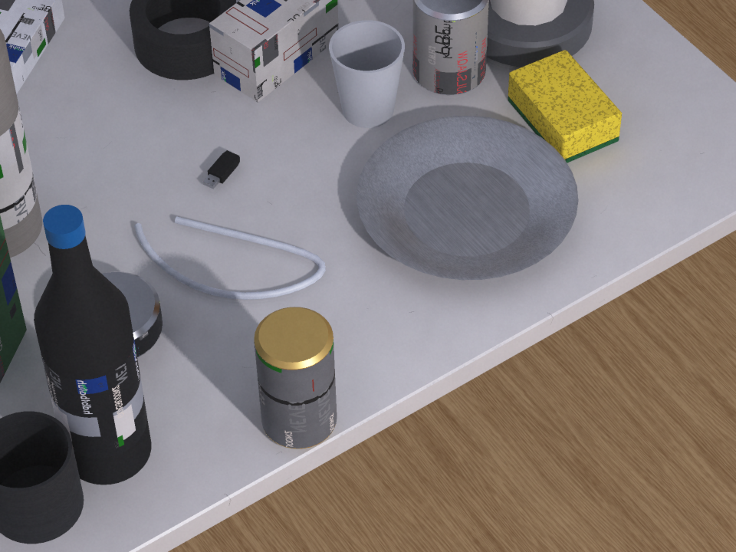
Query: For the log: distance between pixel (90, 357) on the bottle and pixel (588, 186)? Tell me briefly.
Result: Straight line: 0.57 metres.
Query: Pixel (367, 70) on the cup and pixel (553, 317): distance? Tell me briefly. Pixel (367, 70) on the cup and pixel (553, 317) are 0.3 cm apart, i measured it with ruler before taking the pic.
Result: 0.3 cm can't be right. It looks like about 0.3 metres.
